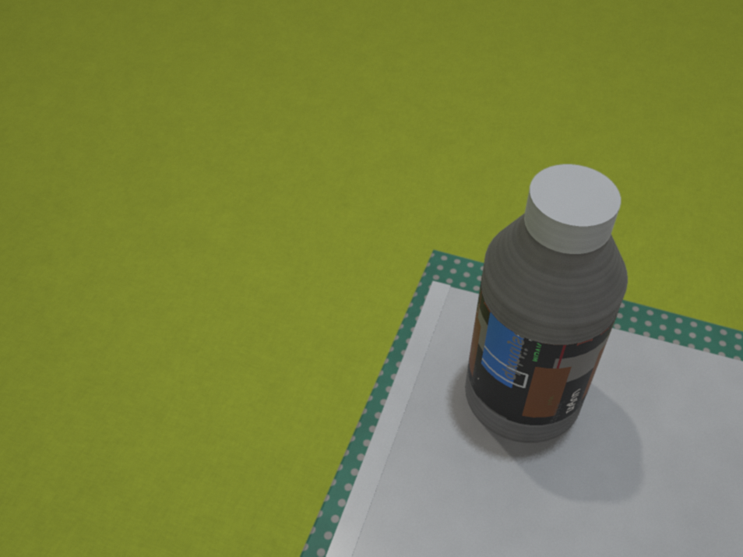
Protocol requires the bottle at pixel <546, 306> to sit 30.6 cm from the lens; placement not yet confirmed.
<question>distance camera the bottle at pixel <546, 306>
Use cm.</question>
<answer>25.9</answer>
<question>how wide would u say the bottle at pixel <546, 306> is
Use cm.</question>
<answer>5</answer>
